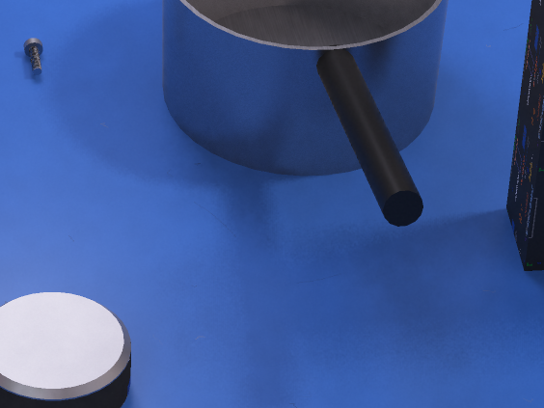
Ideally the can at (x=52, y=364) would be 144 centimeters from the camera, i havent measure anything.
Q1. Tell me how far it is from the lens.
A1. Roughly 177 centimeters.

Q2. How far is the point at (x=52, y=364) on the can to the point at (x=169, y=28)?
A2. Roughly 27 centimeters.

